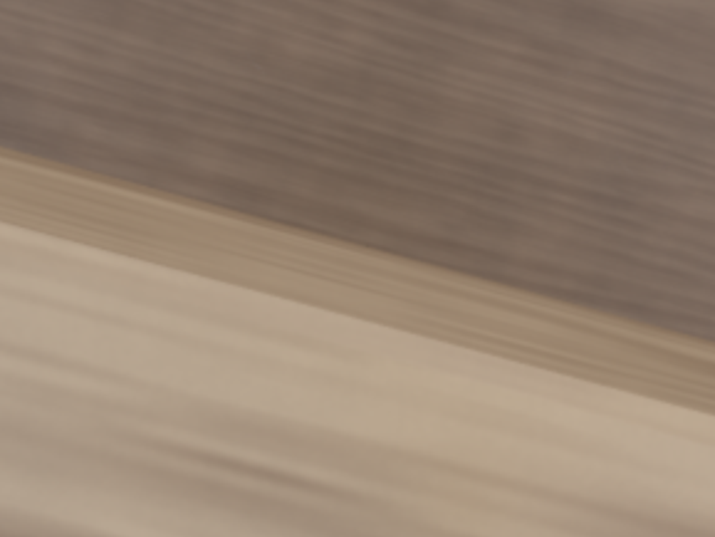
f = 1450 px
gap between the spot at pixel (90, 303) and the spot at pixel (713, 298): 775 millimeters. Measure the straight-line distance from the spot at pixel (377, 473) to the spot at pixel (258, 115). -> 722 millimeters
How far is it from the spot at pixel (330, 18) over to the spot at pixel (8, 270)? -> 716 millimeters
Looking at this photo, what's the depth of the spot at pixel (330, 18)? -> 819 millimeters
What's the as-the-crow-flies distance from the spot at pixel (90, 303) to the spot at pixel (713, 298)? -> 775 millimeters
